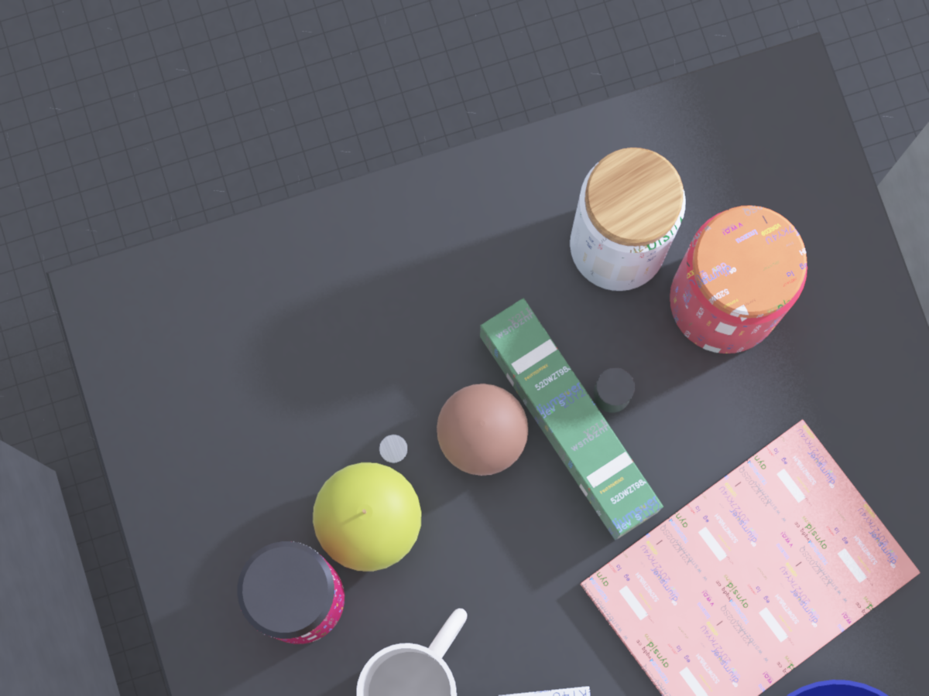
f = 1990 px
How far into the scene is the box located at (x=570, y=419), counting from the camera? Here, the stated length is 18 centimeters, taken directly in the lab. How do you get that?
Physical size ≈ 18.0 cm (your figure)
Edge pixels: (499, 313), (639, 523)
Size in pixels = √((639 − 499)² + (523 − 313)²) = 252 px
Depth = focal length × physical size ÷ size in pixels = 1990 × 18.0 ÷ 252 = 142.1 cm
